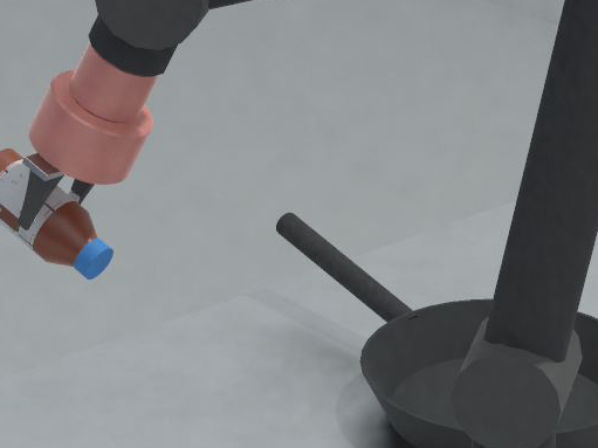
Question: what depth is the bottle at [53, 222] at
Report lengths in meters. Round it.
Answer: I'd say 2.7m.

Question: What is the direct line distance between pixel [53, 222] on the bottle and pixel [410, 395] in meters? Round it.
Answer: 0.4m

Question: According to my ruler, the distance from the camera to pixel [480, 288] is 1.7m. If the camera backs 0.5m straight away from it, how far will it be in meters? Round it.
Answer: That would be 2.2m.

